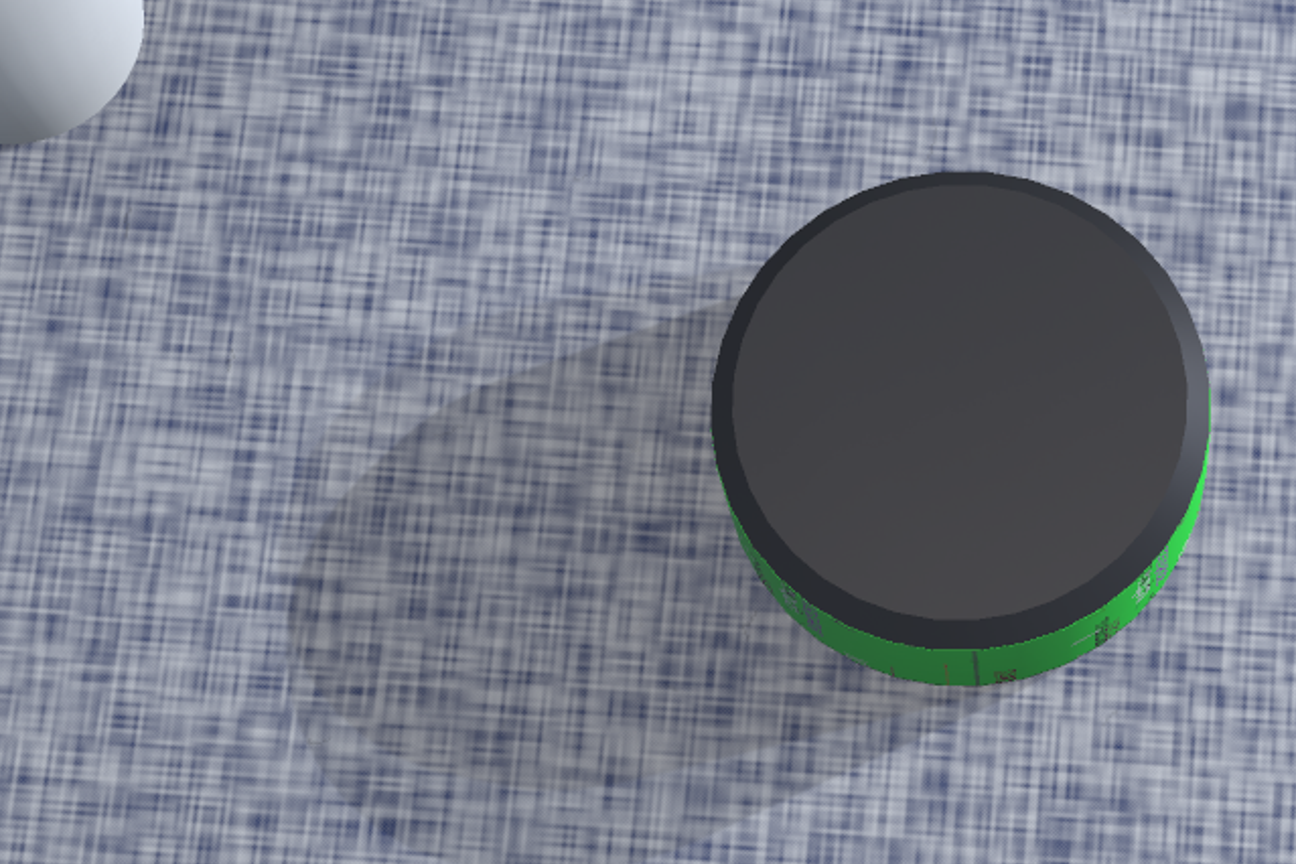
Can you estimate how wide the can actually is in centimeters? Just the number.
8.4
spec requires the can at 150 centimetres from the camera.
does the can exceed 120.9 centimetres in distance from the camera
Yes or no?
No
